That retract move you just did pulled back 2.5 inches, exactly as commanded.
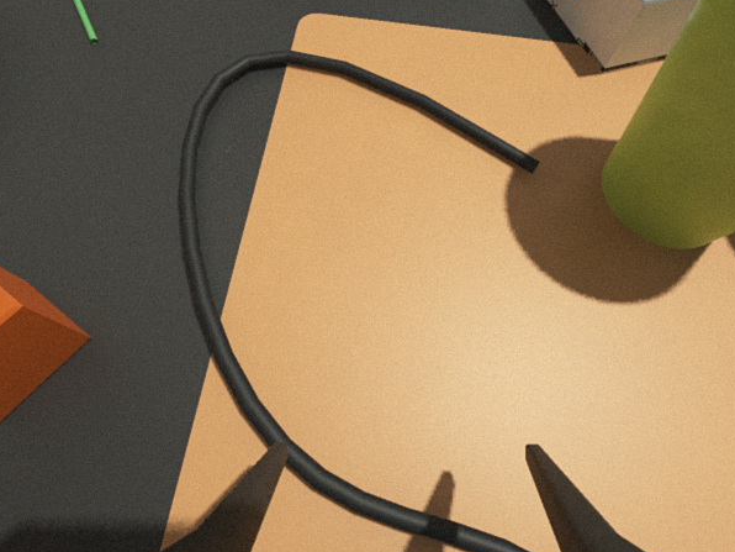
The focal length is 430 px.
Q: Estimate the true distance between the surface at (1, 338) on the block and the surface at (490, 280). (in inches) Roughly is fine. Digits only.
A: 6
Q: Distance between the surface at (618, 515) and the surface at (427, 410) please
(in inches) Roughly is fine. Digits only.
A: 3
